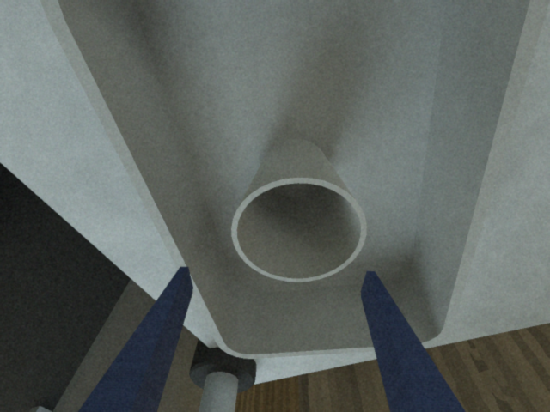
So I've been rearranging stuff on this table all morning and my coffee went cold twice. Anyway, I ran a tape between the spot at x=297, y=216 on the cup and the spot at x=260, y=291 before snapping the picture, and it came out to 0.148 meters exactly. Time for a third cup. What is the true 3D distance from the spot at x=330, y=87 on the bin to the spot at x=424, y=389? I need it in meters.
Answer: 0.194 meters.
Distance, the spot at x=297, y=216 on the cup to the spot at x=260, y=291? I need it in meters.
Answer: 0.148 meters.
